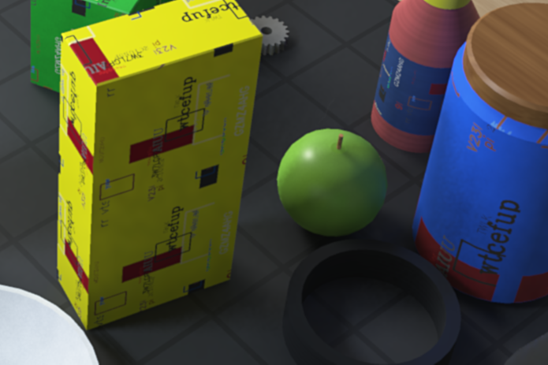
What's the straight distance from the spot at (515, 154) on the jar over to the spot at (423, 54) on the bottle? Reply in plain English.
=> Straight-line distance, the spot at (515, 154) on the jar to the spot at (423, 54) on the bottle: 12.4 centimeters.
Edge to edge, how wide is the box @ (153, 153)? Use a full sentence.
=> The width across the box @ (153, 153) works out to 9.6 centimeters.
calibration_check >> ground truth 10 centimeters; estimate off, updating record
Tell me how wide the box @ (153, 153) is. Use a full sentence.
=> The true width of the box @ (153, 153) is 10 centimeters.
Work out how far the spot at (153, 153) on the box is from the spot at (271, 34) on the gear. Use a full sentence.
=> In the real scene, the spot at (153, 153) on the box and the spot at (271, 34) on the gear are separated by 27.5 centimeters, point to point.
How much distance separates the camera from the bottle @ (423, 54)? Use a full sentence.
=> The range from the camera to the bottle @ (423, 54) is 92.7 centimeters.
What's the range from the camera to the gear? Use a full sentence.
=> The gear is at a depth of 104.8 centimeters.
